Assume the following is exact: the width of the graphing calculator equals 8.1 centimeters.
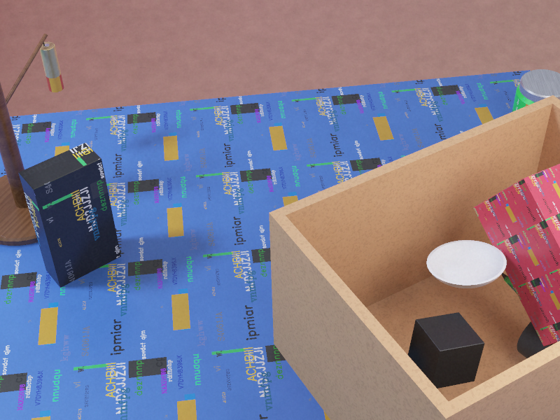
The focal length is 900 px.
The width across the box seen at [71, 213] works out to 9.8 centimeters.
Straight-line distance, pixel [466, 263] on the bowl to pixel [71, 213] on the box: 48.3 centimeters.
